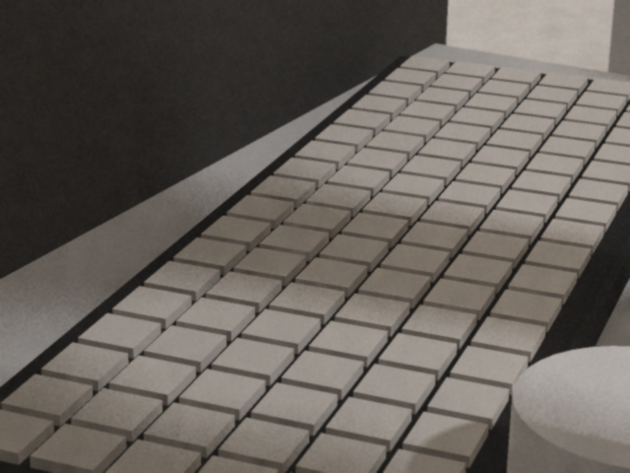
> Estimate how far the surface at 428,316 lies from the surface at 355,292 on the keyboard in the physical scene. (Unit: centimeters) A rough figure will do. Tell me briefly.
~3 centimeters
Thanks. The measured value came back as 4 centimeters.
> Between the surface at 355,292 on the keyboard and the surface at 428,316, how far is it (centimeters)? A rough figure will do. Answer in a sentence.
I get 4 centimeters.
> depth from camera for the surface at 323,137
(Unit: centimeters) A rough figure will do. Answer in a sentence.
The depth is 78 centimeters.
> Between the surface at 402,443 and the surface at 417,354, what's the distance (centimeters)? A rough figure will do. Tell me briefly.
6 centimeters
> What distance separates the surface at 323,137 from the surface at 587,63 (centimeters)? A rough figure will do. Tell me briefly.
Straight line: 370 centimeters.
